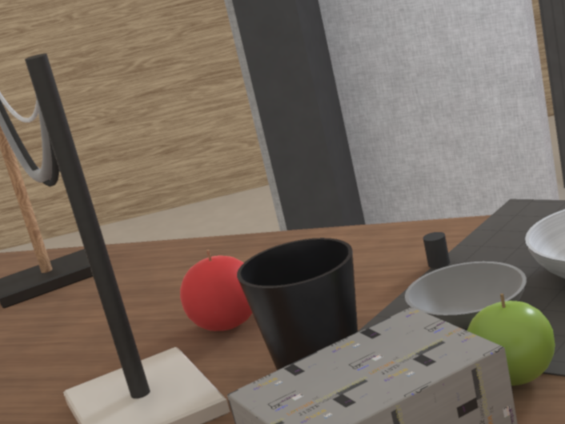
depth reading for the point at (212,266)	932 mm
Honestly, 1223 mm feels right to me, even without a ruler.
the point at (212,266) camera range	932 mm
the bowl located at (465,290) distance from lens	895 mm
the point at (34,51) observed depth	4188 mm
